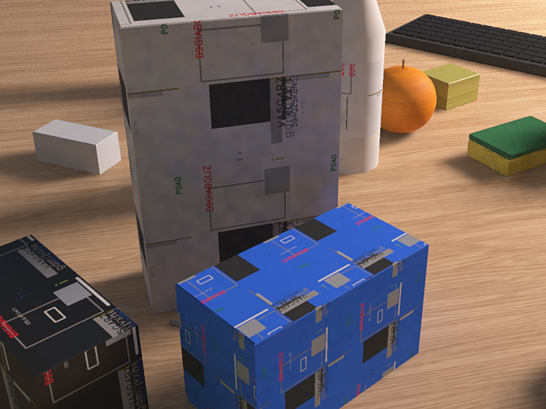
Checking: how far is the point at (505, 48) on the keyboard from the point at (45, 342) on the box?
31.7 inches.
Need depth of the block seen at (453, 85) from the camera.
34.6 inches.
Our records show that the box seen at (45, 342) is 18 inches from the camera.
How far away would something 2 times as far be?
36 inches.
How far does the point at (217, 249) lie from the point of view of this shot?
23.5 inches.
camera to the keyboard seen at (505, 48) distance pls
43.5 inches.
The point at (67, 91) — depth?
40.2 inches.
